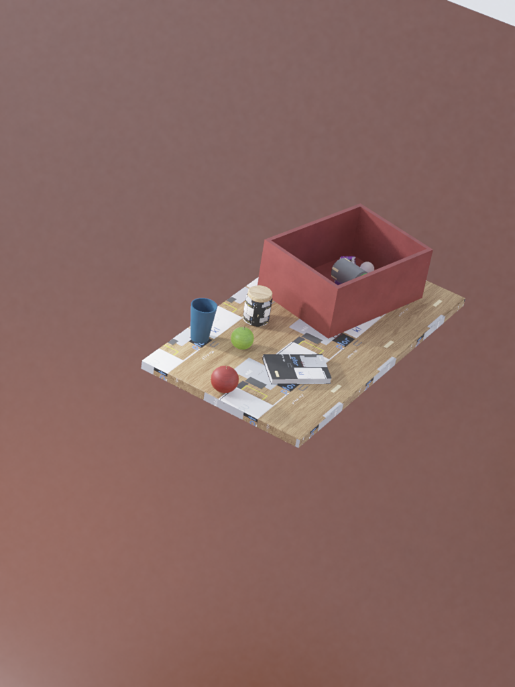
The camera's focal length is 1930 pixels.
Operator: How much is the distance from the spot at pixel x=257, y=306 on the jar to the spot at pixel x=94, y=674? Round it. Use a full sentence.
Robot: The Euclidean distance from the spot at pixel x=257, y=306 on the jar to the spot at pixel x=94, y=674 measures 1.1 m.
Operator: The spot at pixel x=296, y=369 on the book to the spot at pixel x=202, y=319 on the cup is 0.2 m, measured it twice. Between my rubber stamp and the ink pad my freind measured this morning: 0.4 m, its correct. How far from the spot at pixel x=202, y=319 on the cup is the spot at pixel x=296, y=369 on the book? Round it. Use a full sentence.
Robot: Measured in 3D, the distance from the spot at pixel x=296, y=369 on the book to the spot at pixel x=202, y=319 on the cup is 0.2 m.
